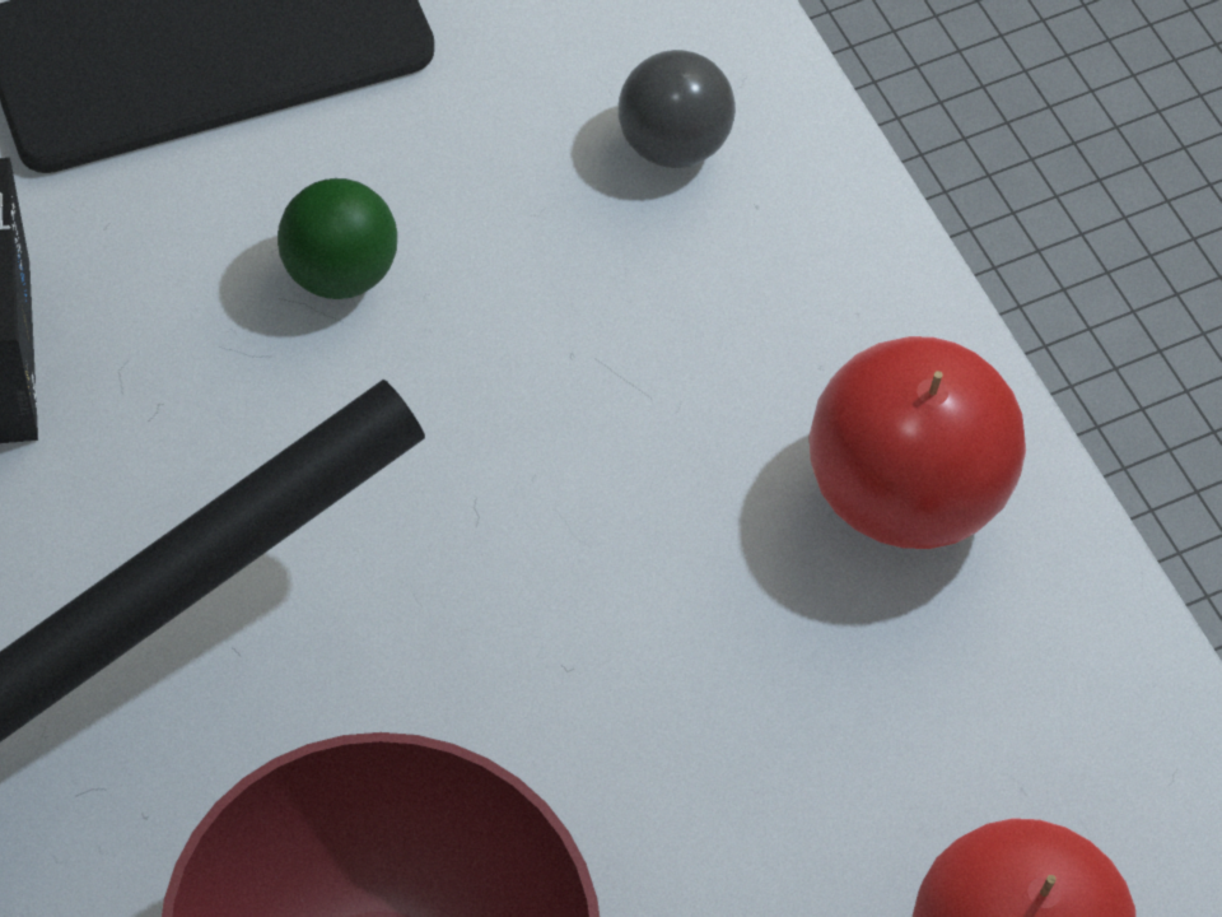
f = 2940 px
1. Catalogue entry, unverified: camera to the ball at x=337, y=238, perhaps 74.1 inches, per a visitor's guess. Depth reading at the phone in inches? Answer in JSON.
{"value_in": 40.2}
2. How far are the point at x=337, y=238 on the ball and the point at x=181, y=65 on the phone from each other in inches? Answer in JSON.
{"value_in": 4.3}
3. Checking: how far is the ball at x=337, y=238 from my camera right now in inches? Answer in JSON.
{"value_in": 37.4}
